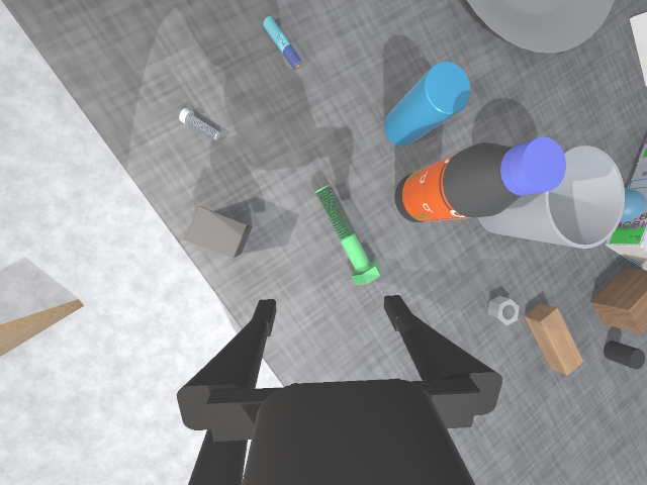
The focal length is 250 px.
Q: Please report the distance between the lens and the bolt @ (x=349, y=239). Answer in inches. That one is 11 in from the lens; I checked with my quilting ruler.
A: 11 in
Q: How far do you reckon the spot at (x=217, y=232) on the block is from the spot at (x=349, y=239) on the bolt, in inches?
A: 5.4 in
